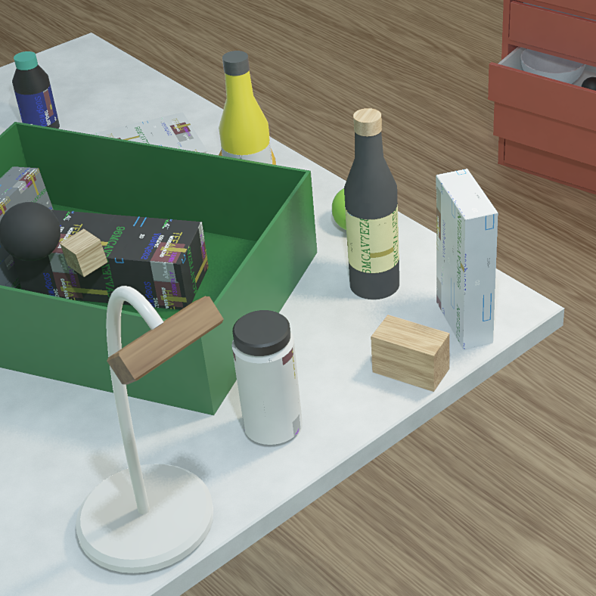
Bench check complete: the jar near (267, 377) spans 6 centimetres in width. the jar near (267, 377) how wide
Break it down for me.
Physical size: about 6.0 cm (as stated)
There's nothing to calculate: the width is 6.0 cm.
